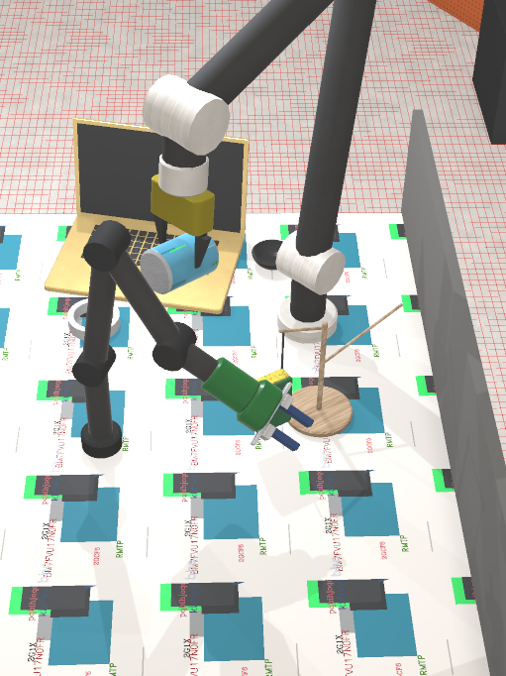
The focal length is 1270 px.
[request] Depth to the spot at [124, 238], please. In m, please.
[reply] 1.9
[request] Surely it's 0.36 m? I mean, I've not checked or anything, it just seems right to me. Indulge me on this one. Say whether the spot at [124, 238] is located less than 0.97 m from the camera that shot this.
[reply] No
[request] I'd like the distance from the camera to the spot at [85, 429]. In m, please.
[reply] 2.2
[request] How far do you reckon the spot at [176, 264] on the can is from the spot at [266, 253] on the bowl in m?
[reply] 0.65
